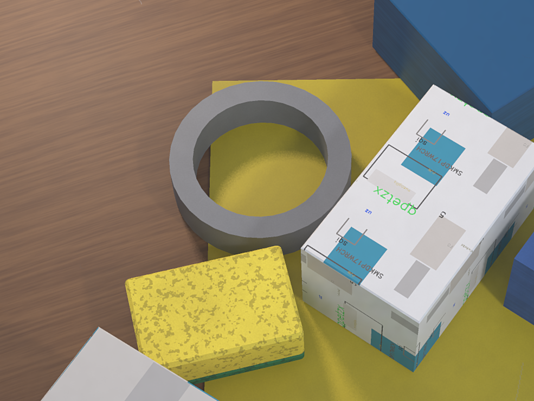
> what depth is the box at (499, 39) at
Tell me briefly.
Depth: 83.9 cm.
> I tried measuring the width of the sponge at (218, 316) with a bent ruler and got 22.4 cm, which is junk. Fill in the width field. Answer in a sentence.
It's about 8.5 cm across.
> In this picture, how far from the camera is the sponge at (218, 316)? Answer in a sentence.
I'd estimate 78.8 cm.
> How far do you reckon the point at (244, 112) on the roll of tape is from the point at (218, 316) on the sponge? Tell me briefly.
~13.9 cm
